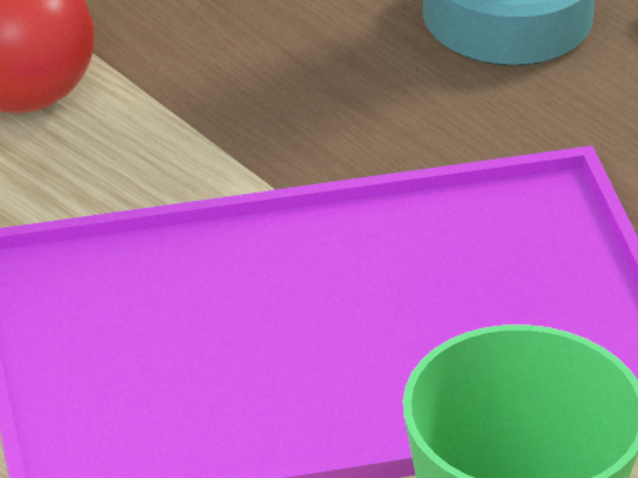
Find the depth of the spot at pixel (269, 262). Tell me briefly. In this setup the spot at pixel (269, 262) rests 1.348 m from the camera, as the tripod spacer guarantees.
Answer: You said it's 1.348 m.
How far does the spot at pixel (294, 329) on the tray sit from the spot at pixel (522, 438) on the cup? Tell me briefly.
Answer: I get 0.152 m.
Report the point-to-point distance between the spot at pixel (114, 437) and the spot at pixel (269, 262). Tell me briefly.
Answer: Straight line: 0.145 m.
